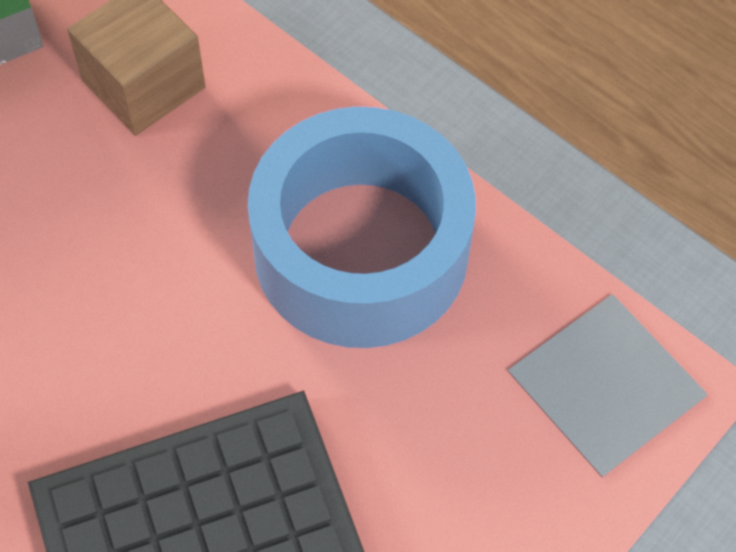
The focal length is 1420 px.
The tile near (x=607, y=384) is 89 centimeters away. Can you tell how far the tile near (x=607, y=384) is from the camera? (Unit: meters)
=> 0.89
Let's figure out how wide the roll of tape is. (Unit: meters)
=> 0.137
